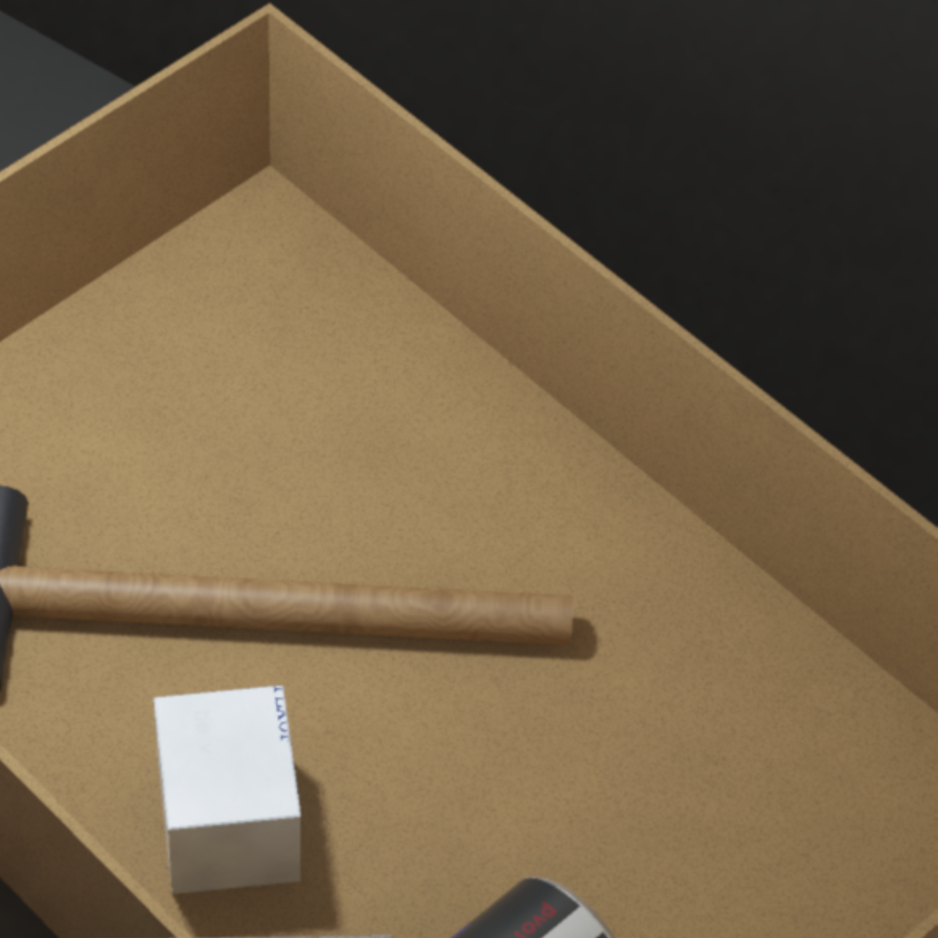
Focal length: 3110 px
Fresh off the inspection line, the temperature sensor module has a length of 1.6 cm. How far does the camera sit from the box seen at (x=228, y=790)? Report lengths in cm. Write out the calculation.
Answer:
True size: about 9.1 cm
Edges: (219, 693), (238, 887)
Size in pixels = sqrt((238 - 219)^2 + (887 - 693)^2) = 195 px
Distance = focal length * true size / size in pixels = 3110 * 9.1 / 195 = 145.1 cm
